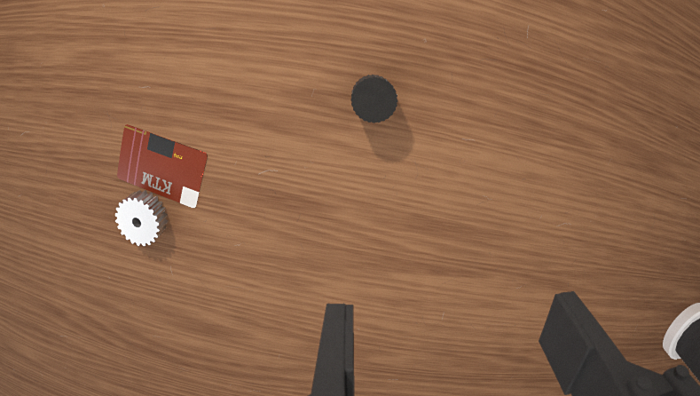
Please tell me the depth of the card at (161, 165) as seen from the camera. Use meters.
0.318 m
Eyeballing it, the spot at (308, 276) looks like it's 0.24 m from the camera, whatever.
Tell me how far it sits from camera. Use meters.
0.357 m
